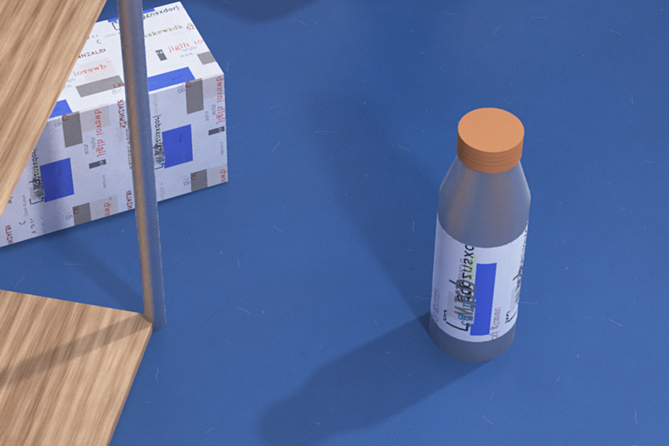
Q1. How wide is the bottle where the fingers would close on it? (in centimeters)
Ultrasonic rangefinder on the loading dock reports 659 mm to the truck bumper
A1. roughly 4.2 centimetres

